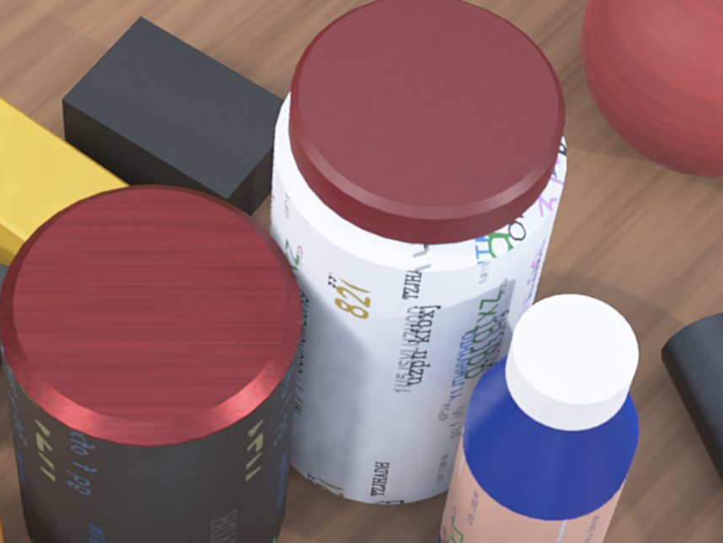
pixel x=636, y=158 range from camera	70.7 cm.
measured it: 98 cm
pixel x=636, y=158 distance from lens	98 cm.
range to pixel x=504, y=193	71.3 cm.
